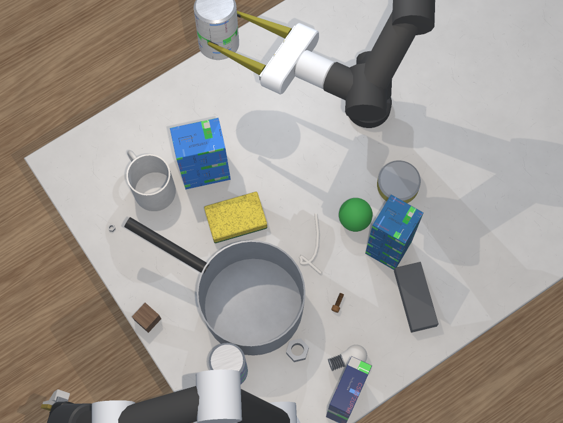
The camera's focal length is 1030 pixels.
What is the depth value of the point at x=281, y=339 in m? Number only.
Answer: 1.9
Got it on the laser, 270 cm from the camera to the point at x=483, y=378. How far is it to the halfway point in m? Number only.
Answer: 1.35
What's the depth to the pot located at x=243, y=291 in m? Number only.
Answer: 2.02
